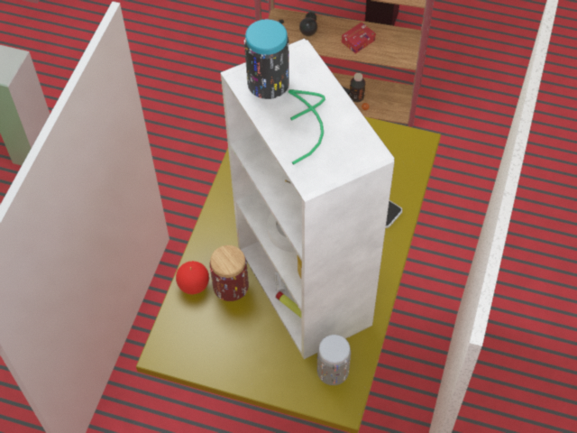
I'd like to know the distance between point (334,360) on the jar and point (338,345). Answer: 0.03 meters
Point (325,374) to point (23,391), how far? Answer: 0.88 meters
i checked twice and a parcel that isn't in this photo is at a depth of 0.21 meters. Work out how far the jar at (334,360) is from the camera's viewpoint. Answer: 2.09 meters
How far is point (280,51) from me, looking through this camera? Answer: 1.72 meters
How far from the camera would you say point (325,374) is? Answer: 2.15 meters
